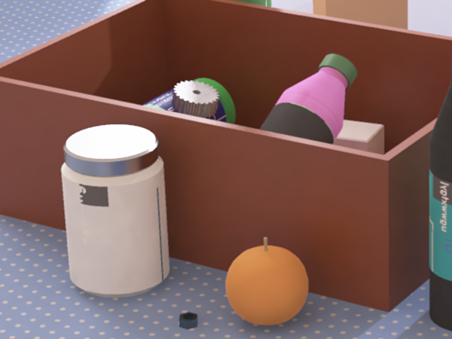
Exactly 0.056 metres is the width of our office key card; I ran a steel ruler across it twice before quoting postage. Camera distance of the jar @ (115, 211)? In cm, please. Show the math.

Physical span ~ 13.0 cm
Opposite edges: (109, 125), (122, 297)
Span in the image = sqrt((122 - 109)**2 + (297 - 125)**2) = 172 px
Focal length ~ 1850 px
Depth = focal length * physical span / span in the image = 1850 * 13.0 / 172 = 139.8 cm
